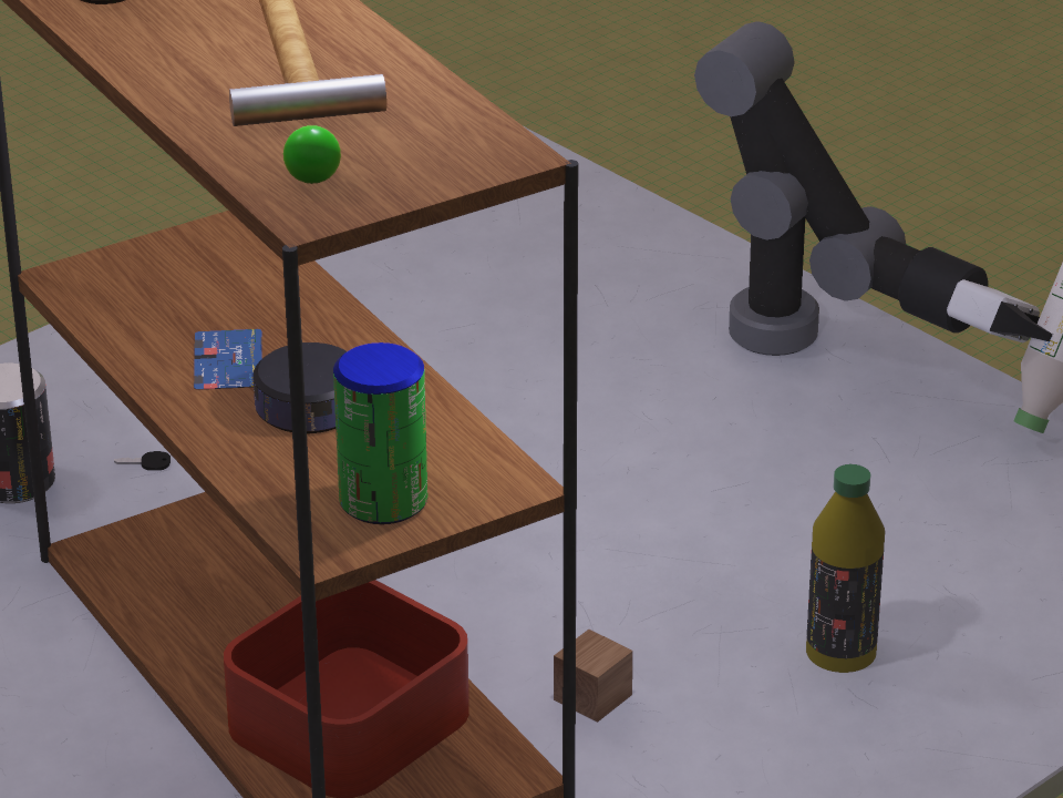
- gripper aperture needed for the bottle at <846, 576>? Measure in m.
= 0.06
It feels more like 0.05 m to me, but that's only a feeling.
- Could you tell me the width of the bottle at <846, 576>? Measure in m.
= 0.06
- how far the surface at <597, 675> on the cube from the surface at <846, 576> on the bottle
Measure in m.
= 0.22
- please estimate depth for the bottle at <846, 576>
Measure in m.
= 2.57
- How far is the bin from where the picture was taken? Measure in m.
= 2.58
